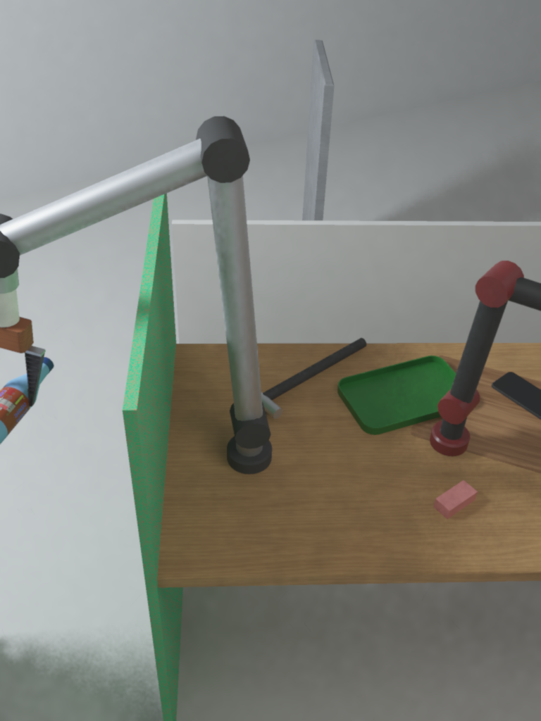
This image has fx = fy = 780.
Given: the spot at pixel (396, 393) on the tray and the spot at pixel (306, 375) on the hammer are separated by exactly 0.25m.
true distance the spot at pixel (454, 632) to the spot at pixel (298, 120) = 3.6m
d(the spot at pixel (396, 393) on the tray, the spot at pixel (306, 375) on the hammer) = 0.25m
